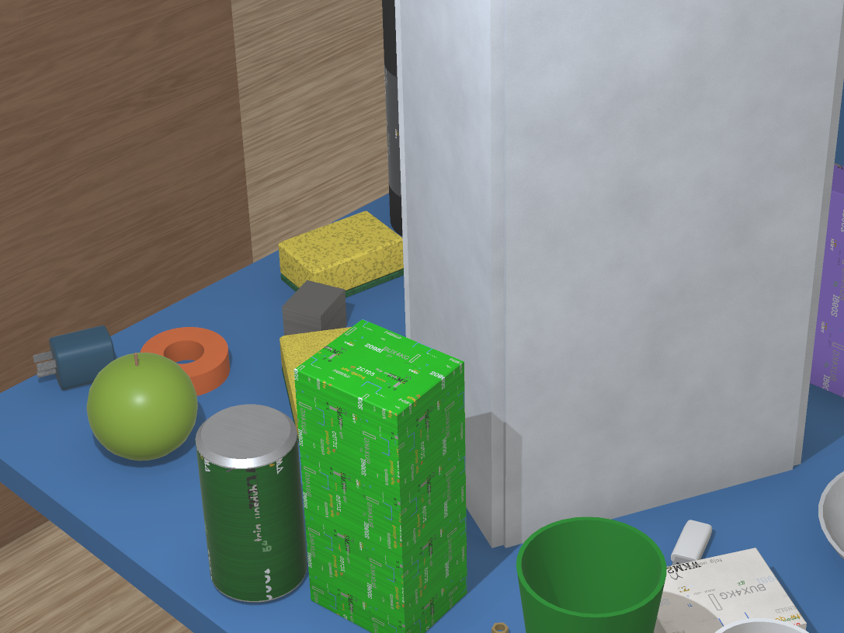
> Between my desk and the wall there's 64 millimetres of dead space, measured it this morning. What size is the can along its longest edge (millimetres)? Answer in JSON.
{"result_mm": 133}
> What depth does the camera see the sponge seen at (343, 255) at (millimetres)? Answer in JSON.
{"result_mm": 1544}
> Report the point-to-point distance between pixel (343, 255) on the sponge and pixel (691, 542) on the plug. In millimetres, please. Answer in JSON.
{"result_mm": 414}
